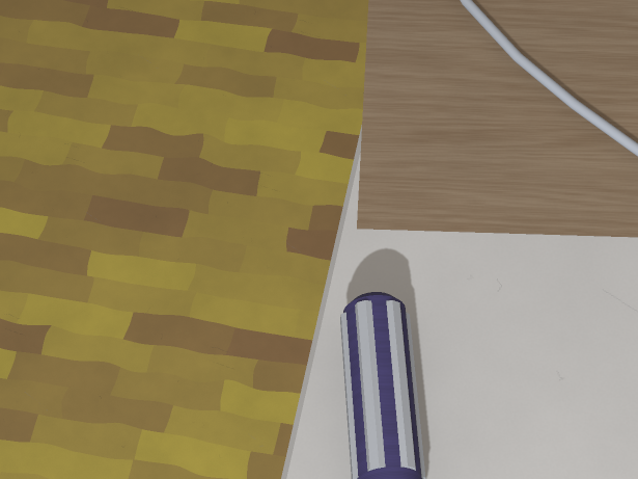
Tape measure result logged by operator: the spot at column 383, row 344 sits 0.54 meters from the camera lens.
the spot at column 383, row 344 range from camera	0.54 meters.
